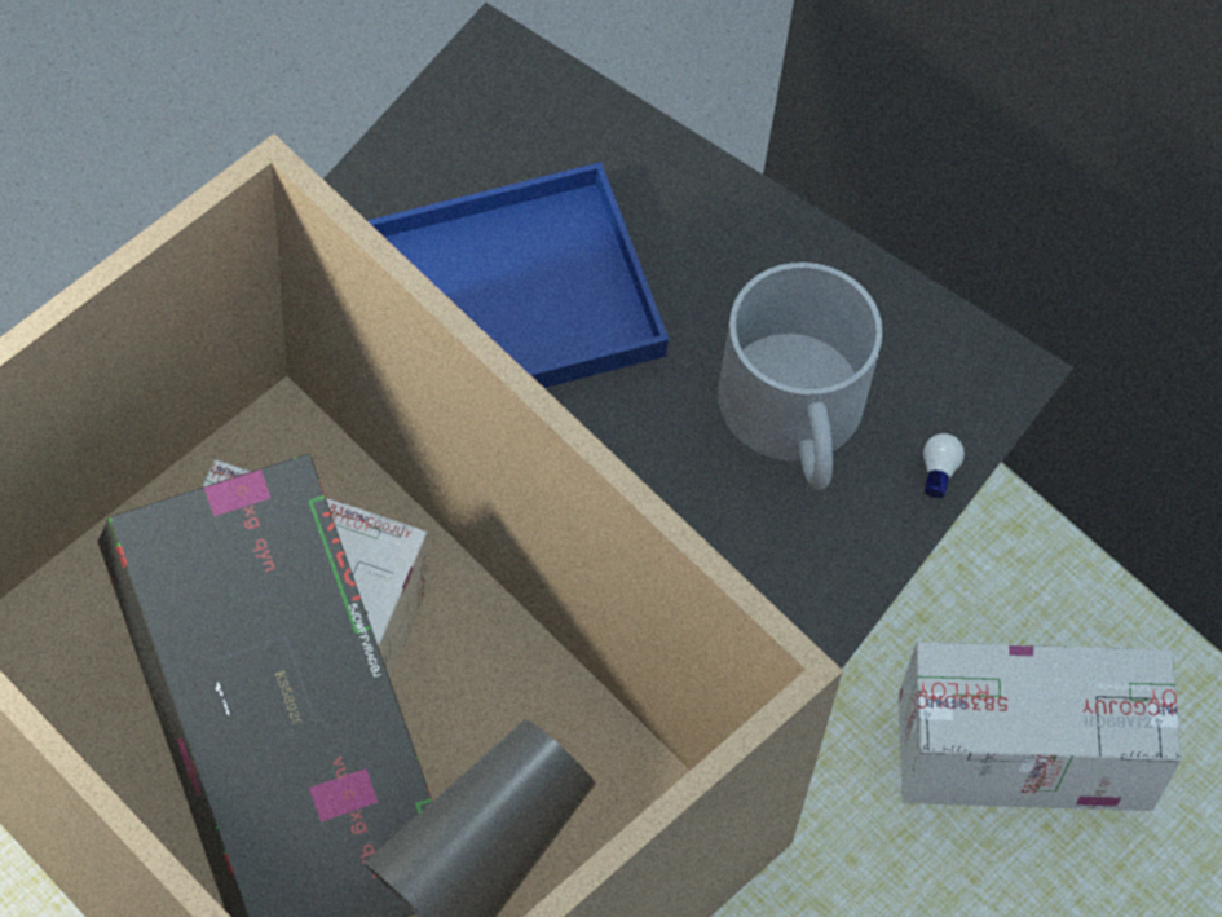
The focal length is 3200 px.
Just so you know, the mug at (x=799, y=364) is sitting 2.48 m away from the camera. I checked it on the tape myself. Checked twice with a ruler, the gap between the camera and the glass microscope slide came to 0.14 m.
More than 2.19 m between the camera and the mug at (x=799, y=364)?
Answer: Yes.
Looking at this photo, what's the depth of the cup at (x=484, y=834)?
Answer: 2.1 m.
